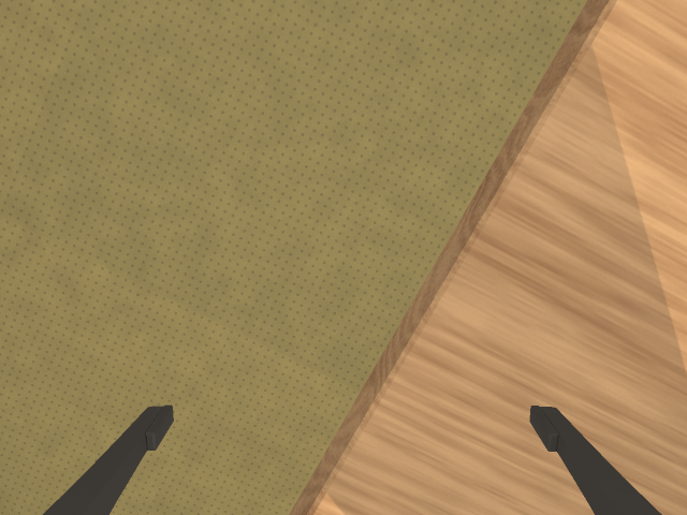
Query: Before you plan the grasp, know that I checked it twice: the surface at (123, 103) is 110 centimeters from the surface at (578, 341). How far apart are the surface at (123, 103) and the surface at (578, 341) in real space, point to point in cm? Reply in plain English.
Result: It comes to 110 centimeters.
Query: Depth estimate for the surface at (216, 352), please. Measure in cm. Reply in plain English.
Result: That's 122.7 centimeters.
